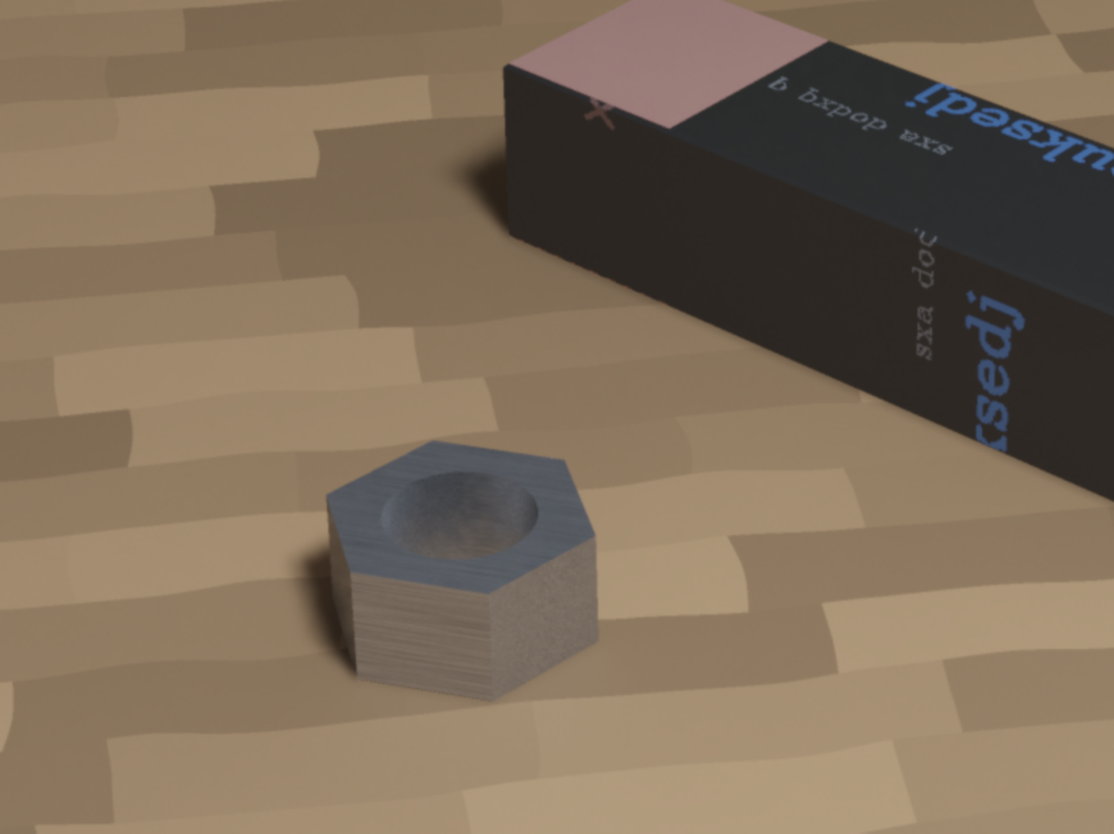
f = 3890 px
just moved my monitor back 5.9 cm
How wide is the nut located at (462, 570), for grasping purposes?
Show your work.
Depth ≈ 60.3 cm
Edge pixels: (333, 579), (595, 562)
Size in pixels = √((595 - 333)² + (579 - 562)²) = 263 px
True size = depth × size in pixels / focal length = 60.3 × 263 / 3890 = 4.1 cm
